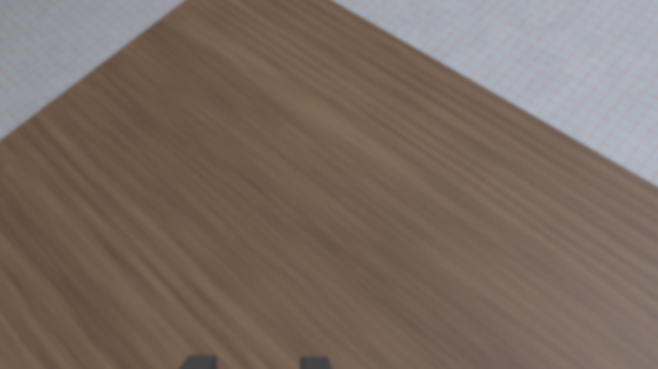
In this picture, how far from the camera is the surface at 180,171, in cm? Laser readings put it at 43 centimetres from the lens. Seen from the camera, the surface at 180,171 lies at a depth of 43 centimetres.
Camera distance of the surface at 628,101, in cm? The z-distance from the camera to the surface at 628,101 is 141.8 centimetres.
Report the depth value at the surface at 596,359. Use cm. The camera sees the surface at 596,359 at a depth of 33.2 centimetres.
